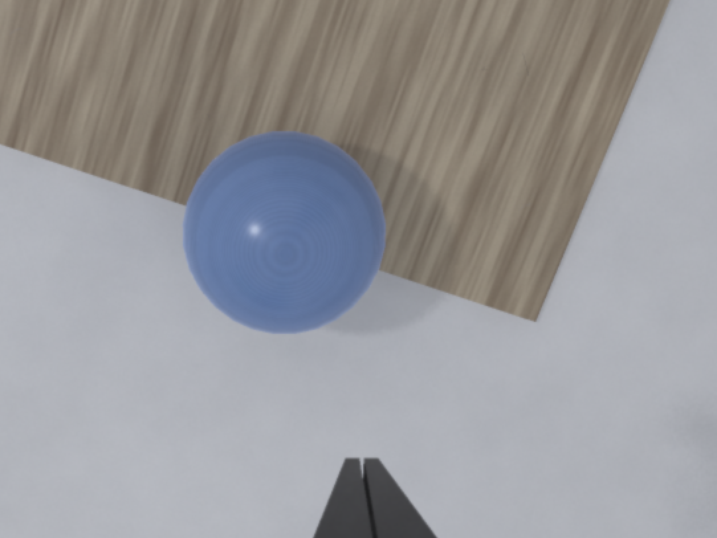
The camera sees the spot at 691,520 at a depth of 39.3 cm.
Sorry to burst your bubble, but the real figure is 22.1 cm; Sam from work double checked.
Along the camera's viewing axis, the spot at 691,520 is 22.1 cm out.
